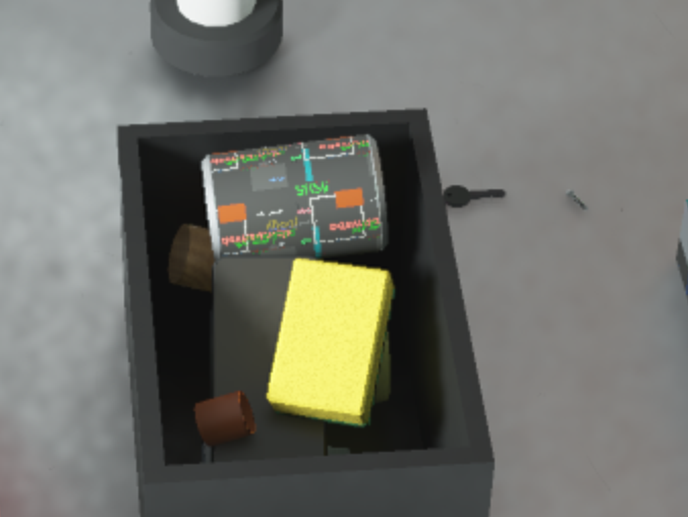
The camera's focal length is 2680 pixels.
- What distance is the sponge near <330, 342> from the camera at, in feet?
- 5.3 ft
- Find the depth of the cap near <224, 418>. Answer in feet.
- 5.3 ft
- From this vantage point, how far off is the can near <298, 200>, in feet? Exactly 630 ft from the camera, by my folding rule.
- 630 ft can't be right. It looks like about 5.5 ft.
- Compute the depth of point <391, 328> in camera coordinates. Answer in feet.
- 6 ft
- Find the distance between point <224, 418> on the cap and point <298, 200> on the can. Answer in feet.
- 0.5 ft
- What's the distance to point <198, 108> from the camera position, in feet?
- 6.5 ft
